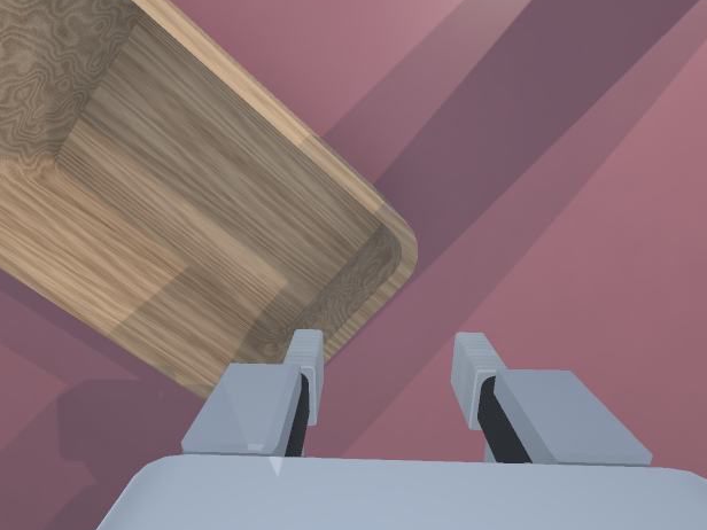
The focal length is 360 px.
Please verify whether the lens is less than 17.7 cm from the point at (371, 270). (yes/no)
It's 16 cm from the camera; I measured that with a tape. yes
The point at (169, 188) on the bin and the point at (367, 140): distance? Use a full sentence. The segment joining the point at (169, 188) on the bin and the point at (367, 140) has a length of 11.1 cm.
